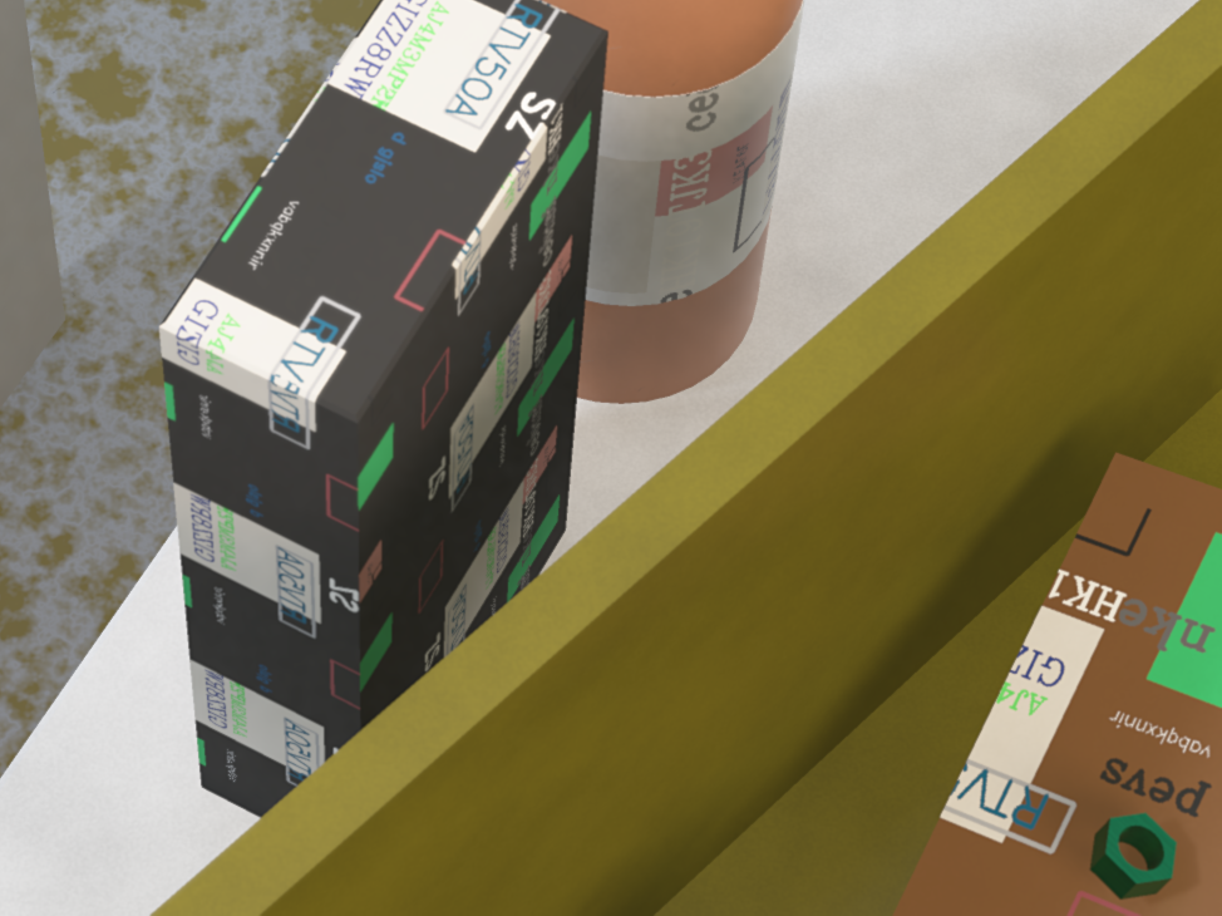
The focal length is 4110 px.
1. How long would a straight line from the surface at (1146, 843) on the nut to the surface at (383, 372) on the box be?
I'd say 175 millimetres.
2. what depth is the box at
The camera is 647 millimetres from the box.
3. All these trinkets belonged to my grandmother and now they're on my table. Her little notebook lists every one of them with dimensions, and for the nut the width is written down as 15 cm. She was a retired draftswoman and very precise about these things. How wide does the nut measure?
Roughly 15 millimetres. The 15 cm figure must have the wrong number or unit.
